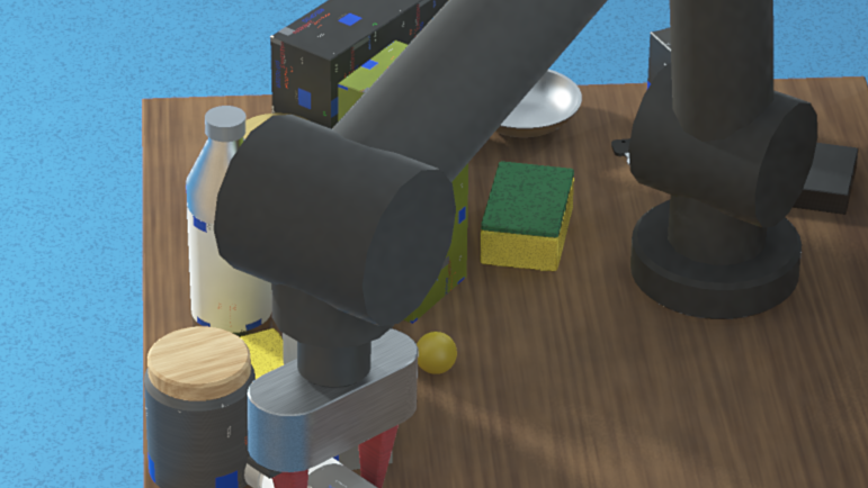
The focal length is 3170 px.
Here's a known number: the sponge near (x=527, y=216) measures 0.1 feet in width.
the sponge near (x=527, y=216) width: 0.1 feet.
